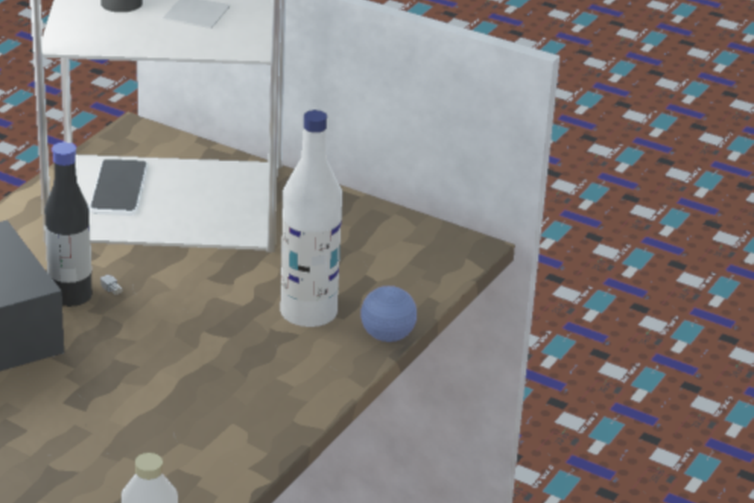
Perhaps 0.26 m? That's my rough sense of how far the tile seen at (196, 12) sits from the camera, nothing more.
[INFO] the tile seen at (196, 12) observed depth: 2.8 m
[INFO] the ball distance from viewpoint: 2.62 m
